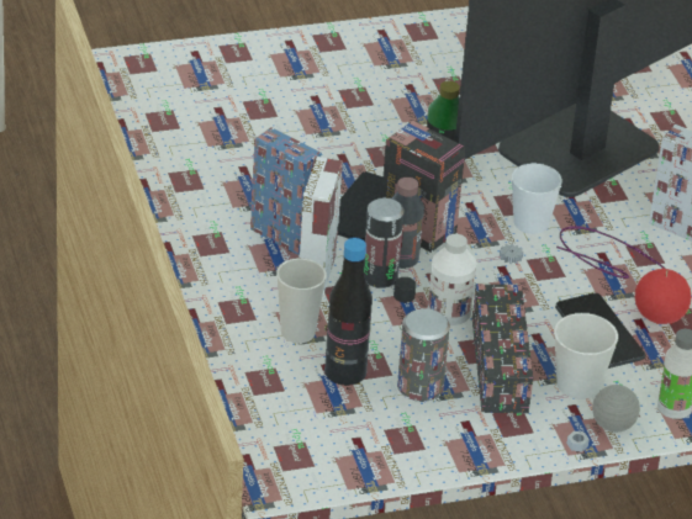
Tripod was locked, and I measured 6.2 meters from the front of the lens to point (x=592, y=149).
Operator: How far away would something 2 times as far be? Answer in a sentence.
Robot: That would be 12.4 meters.
